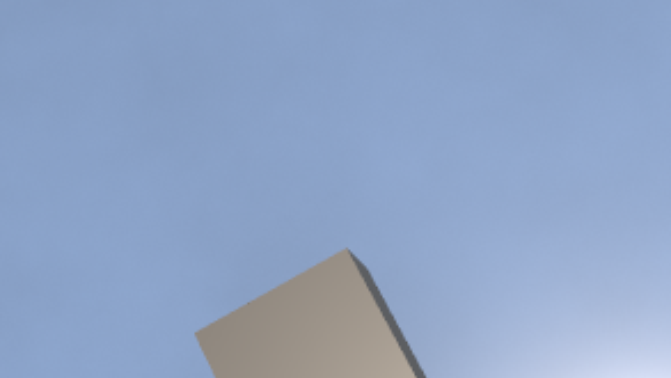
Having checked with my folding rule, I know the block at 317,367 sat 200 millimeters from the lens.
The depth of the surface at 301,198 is 244 millimeters.
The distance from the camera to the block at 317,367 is 200 millimeters.
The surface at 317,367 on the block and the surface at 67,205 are 88 millimeters apart.
